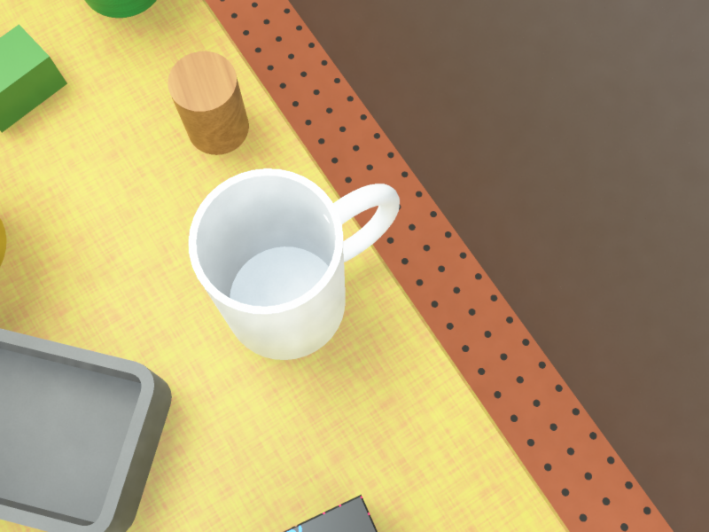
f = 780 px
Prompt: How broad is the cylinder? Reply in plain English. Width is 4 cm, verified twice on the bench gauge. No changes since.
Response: 4 cm, as you mentioned.

